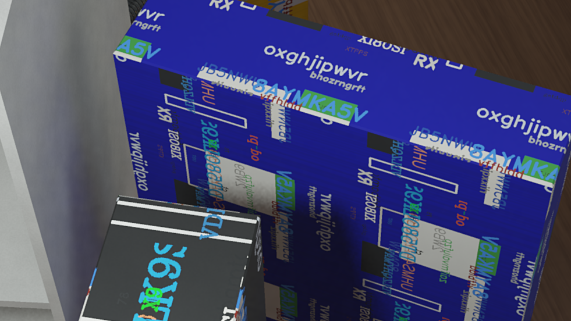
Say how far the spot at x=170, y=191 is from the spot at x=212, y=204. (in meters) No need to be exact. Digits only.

0.02

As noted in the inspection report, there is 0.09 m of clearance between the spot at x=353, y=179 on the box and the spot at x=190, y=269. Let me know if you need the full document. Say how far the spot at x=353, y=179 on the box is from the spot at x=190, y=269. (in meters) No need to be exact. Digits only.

0.09

